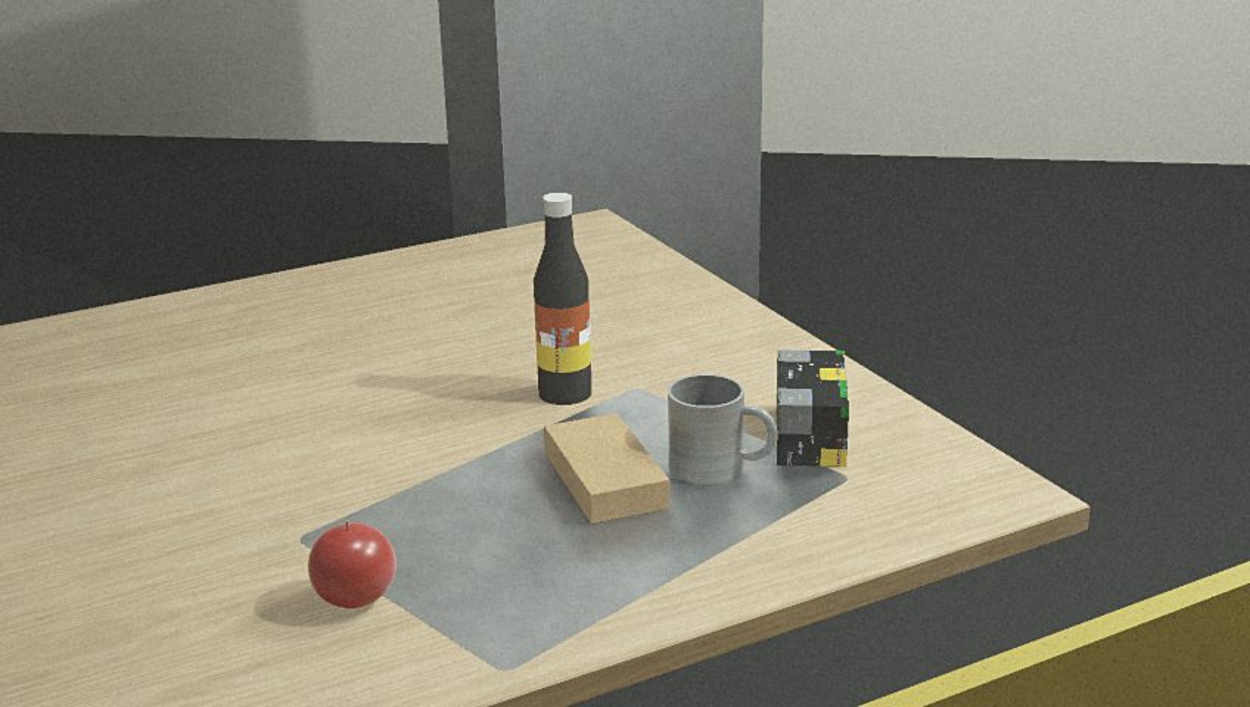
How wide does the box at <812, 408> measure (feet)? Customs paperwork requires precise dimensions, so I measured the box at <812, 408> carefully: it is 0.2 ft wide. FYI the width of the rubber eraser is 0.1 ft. 0.2 ft
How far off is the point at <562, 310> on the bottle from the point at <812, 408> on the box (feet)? around 0.9 ft
